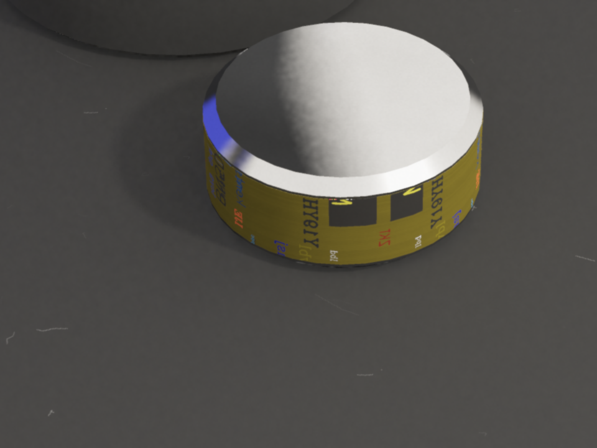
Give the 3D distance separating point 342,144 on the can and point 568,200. 8 centimetres
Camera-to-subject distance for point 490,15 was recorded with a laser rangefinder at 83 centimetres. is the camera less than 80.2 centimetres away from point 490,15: no
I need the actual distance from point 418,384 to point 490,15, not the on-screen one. 19.2 centimetres
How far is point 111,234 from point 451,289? 11.2 centimetres
